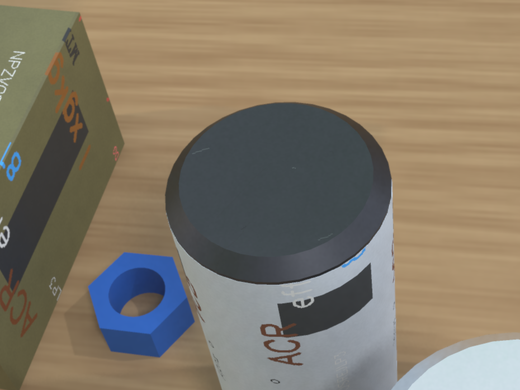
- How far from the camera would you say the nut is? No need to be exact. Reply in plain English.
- I'd say 0.38 m.
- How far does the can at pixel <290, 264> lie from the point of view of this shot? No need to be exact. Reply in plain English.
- I'd say 0.22 m.
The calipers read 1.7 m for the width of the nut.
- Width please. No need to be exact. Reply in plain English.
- I think there's been a mix-up: it looks like 0.03 m, not 1.7 m.
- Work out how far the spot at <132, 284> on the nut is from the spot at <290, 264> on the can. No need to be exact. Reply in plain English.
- That's roughly 0.16 m.
